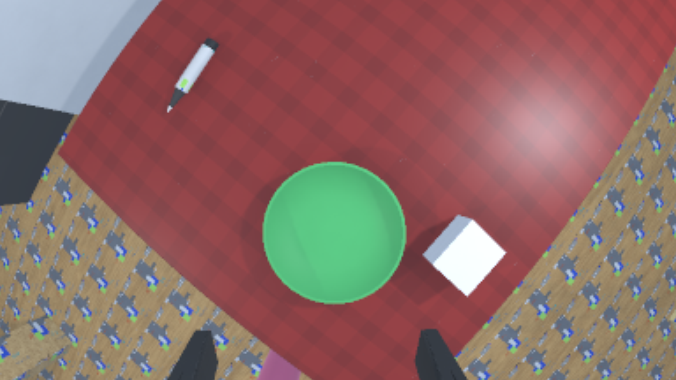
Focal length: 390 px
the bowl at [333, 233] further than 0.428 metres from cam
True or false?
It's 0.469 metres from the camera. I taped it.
true
